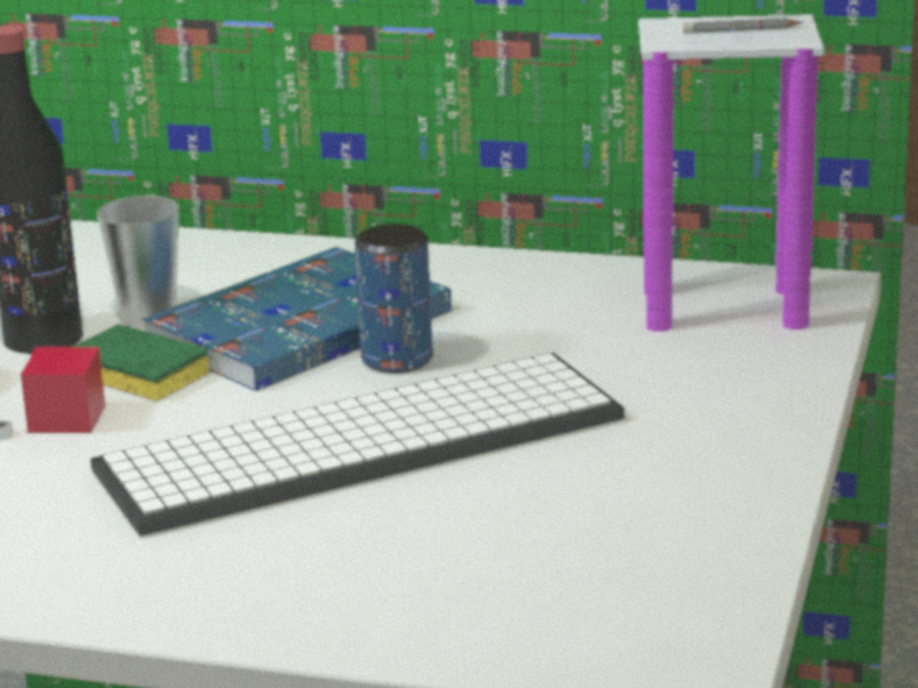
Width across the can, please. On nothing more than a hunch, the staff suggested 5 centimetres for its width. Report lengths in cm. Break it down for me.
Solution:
Distance from the camera ~ 201.7 cm
Opposite edges: (359, 300), (429, 296)
Apparent span = sqrt((429 - 359)**2 + (300 - 296)**2) = 70 px
Focal length ~ 2270 px
Actual span = distance from the camera * apparent span / focal length = 201.7 * 70 / 2270 = 6.2 cm
